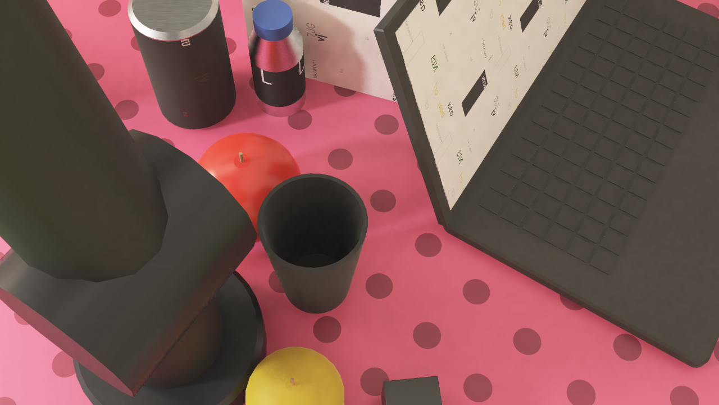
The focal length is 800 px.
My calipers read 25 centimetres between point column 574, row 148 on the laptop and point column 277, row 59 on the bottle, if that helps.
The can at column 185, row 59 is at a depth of 58.5 centimetres.
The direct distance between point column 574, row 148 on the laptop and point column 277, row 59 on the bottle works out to 25 centimetres.
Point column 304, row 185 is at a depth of 53.9 centimetres.
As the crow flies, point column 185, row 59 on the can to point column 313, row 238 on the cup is 16.1 centimetres.
